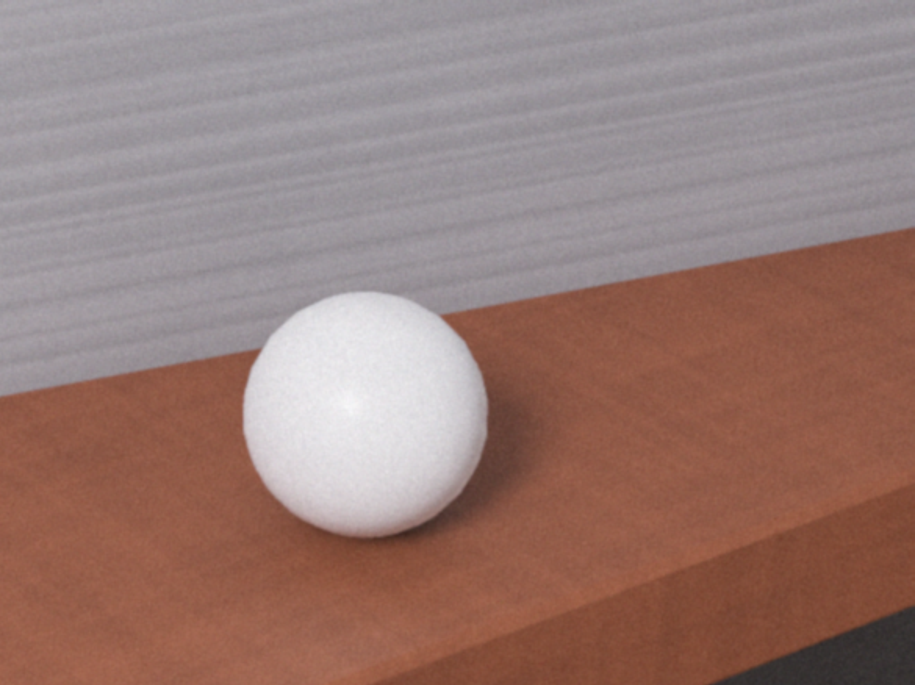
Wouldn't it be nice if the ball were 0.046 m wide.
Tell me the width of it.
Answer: 0.042 m.
